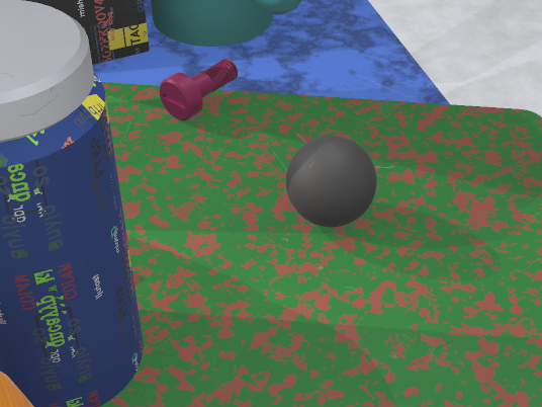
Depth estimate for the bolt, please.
Looks like 0.455 m.
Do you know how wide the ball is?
Approximately 0.038 m.
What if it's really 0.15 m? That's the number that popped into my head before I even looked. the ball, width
The ball: about 0.038 m.
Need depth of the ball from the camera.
0.384 m, roughly.
